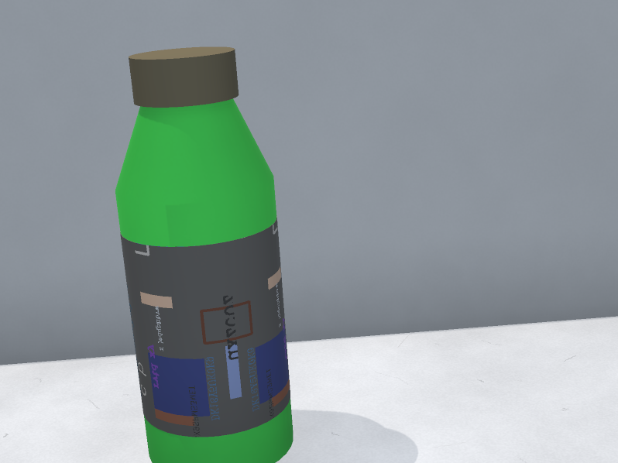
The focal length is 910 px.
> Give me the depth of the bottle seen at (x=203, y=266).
25.3 cm
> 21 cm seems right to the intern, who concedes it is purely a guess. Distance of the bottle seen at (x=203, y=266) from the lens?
25.3 cm
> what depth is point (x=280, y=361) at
27.7 cm
